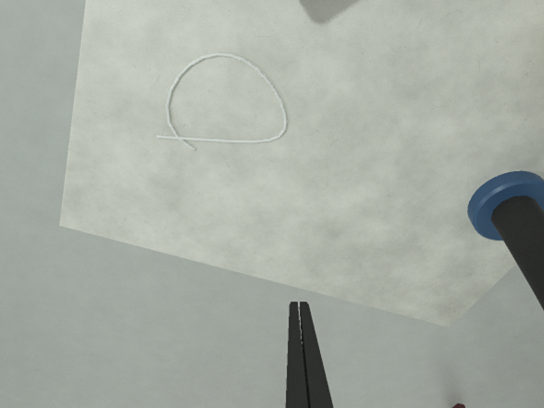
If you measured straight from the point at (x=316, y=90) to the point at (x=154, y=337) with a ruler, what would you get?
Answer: 69.5 inches
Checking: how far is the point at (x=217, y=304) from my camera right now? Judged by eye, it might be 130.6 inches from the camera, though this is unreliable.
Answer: 71.1 inches
